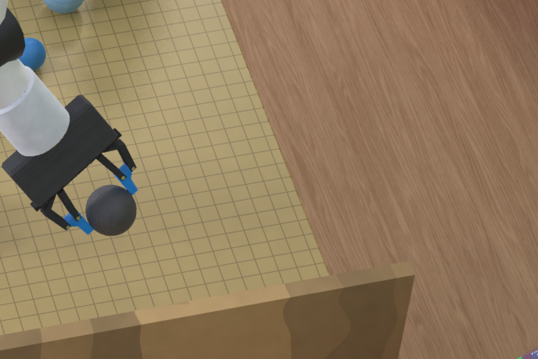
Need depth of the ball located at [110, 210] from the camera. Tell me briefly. The ball located at [110, 210] is at a depth of 11.8 feet.
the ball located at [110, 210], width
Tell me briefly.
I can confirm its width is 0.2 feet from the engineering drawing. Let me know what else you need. The ball located at [110, 210] measures 0.2 feet across.
